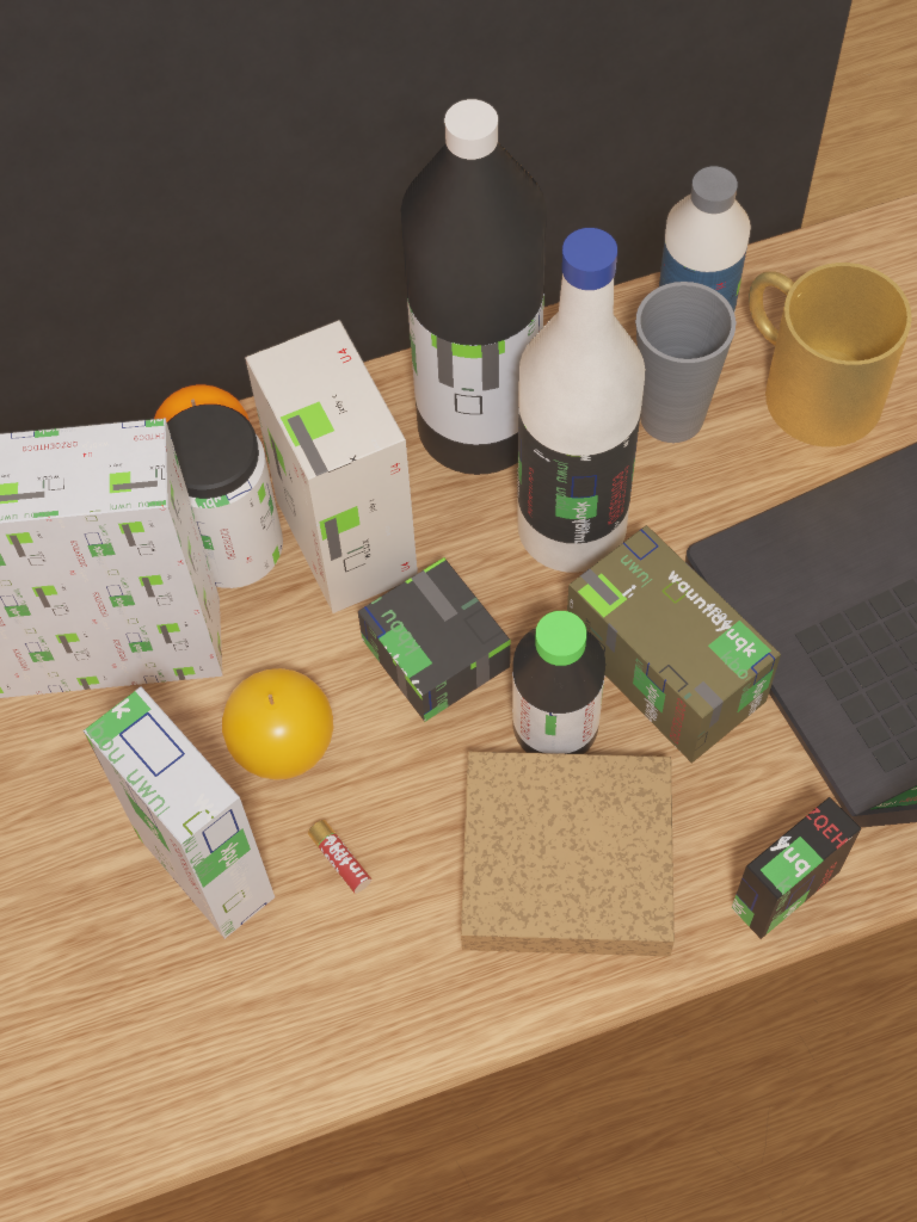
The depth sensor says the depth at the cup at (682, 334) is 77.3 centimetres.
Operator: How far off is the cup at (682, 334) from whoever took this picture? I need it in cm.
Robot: 77.3
